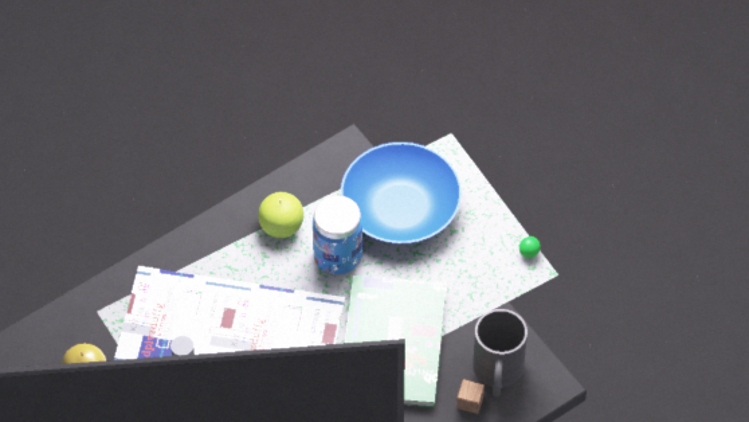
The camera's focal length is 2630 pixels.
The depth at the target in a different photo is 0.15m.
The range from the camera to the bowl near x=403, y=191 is 3.78m.
